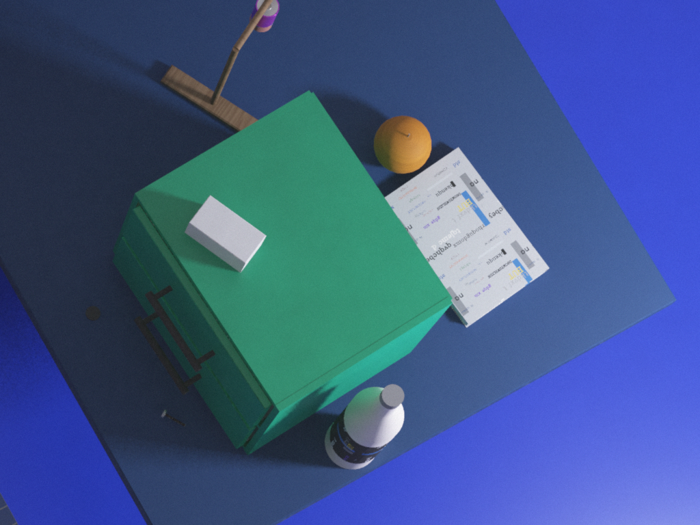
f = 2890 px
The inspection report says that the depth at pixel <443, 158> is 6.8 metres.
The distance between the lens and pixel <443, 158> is 6.8 metres.
